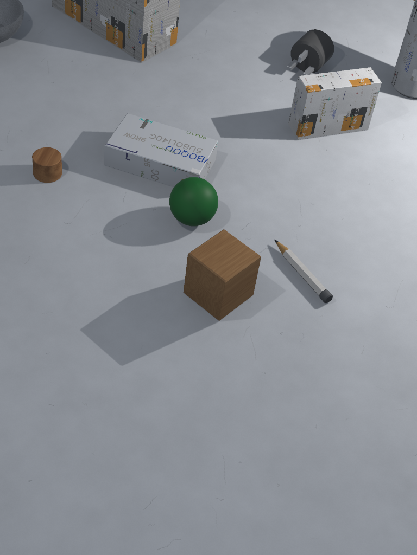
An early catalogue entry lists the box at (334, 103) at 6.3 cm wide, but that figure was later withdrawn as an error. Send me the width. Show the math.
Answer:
Distance from the camera ~ 100.5 cm
Opposite edges: (291, 108), (377, 98)
Span in the image = sqrt((377 - 291)**2 + (108 - 98)**2) = 87 px
Focal length ~ 900 px
Real span = distance from the camera * span in the image / focal length = 100.5 * 87 / 900 = 9.7 cm
